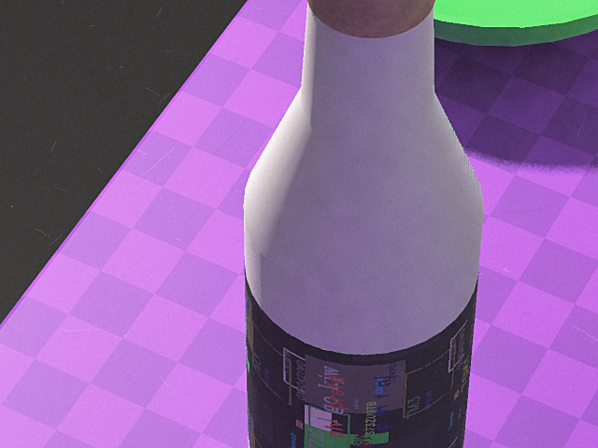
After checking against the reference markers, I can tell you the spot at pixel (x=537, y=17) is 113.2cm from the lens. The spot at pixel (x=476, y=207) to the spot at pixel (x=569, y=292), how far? 21.4cm
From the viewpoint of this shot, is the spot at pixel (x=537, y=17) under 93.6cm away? no
